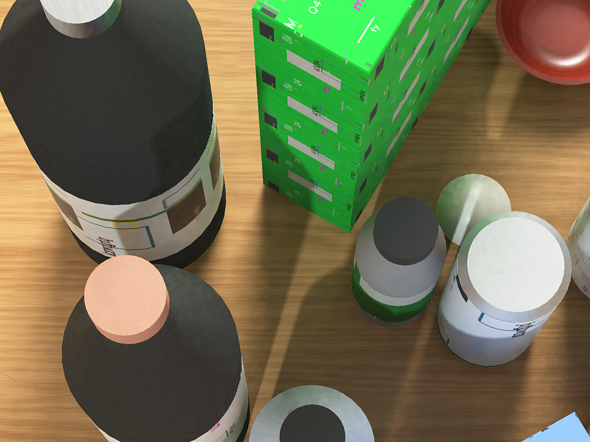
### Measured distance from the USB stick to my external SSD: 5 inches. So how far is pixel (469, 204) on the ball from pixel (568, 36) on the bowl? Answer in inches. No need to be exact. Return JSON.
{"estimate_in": 5}

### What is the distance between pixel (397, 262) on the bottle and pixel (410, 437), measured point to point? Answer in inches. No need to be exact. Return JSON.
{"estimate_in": 6}

